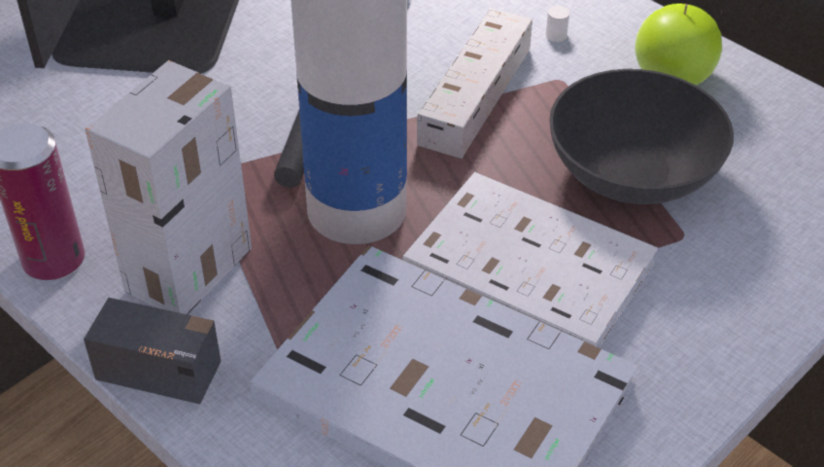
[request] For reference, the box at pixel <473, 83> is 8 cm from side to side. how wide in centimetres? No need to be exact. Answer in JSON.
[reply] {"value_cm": 8}
